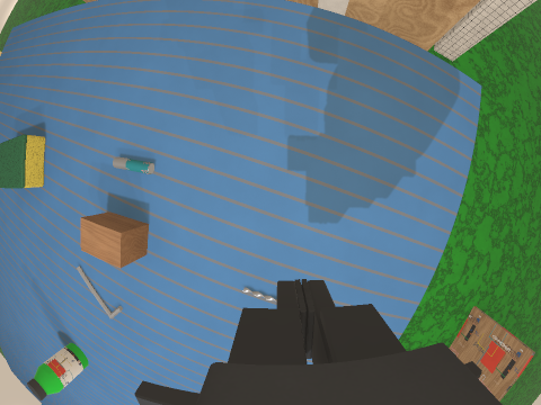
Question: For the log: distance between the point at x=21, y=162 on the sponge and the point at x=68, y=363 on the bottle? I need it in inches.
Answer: A string stretched from the point at x=21, y=162 on the sponge to the point at x=68, y=363 on the bottle would measure 11 inches.

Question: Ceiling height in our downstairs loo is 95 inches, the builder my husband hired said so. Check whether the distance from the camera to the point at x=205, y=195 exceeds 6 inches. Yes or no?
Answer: yes

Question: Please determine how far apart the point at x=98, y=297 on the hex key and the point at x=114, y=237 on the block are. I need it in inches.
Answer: The segment joining the point at x=98, y=297 on the hex key and the point at x=114, y=237 on the block has a length of 5 inches.

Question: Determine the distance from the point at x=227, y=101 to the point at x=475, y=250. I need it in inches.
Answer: Measured in 3D, the distance from the point at x=227, y=101 to the point at x=475, y=250 is 55 inches.

